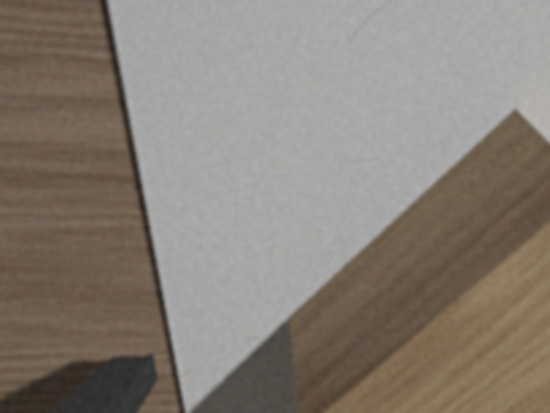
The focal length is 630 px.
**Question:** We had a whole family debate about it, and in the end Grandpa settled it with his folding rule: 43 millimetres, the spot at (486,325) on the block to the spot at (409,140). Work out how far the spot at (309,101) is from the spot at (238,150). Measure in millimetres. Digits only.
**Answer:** 18

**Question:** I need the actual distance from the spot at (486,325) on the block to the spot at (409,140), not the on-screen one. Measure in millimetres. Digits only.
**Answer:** 43

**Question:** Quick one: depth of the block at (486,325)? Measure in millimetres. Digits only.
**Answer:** 110

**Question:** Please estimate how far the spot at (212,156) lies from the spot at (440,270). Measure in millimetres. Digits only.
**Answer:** 51

